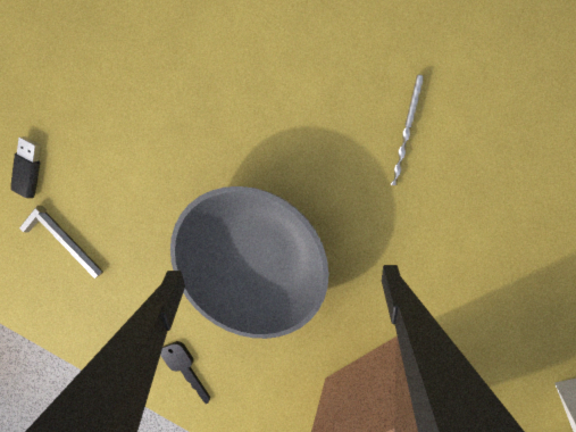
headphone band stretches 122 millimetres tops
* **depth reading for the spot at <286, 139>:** 214 millimetres
